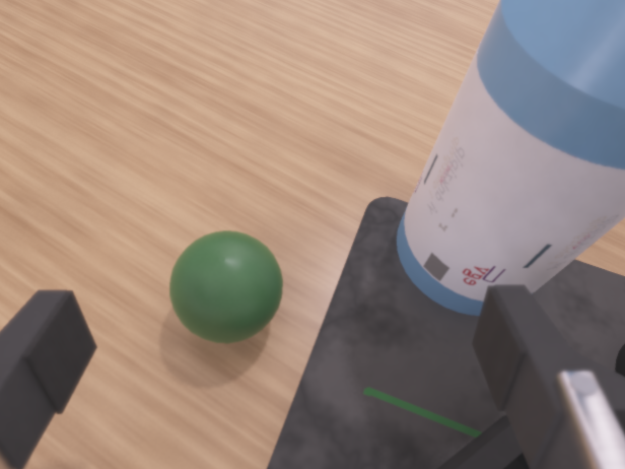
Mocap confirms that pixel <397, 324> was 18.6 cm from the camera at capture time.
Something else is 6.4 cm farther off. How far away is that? 25 cm.
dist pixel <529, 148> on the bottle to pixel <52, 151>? Approximately 22.1 cm.
